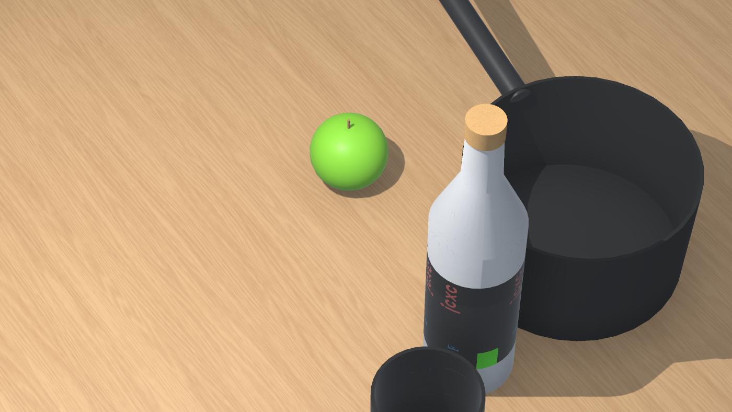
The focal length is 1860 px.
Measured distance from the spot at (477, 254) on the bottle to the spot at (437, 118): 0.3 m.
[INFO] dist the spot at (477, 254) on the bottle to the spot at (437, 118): 0.3 m
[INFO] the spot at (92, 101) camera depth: 1.45 m
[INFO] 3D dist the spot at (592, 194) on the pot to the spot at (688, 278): 0.1 m
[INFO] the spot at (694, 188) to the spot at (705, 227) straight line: 0.08 m
